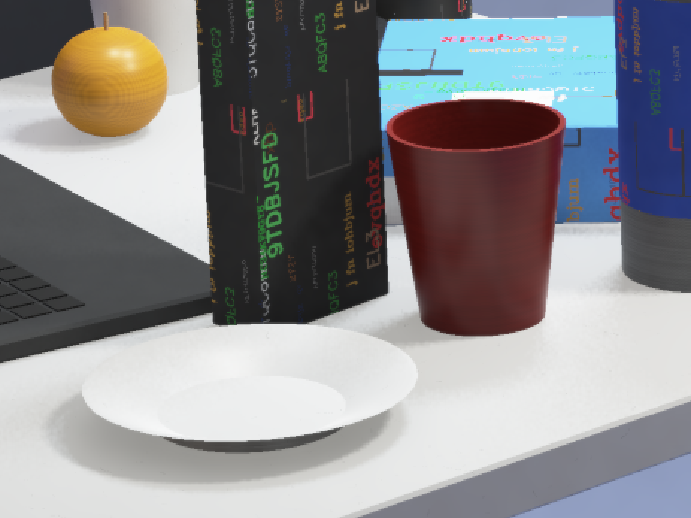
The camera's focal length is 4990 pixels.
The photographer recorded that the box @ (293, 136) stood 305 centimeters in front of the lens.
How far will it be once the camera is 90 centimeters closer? 215 centimeters
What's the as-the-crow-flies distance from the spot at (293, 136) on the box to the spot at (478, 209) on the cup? 13 centimeters
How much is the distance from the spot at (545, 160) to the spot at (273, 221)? 17 centimeters
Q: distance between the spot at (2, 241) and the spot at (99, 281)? 11 centimeters
